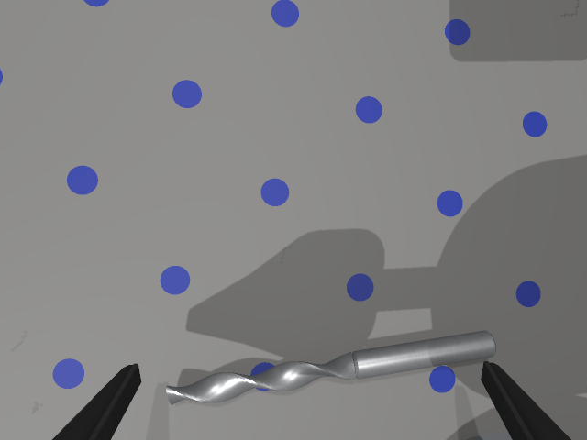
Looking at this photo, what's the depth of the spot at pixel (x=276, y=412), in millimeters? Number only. 124
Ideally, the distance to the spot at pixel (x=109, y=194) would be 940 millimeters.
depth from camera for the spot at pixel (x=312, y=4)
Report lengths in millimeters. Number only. 128
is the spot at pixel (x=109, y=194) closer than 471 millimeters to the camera Yep
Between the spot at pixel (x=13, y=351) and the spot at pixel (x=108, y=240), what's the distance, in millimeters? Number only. 39
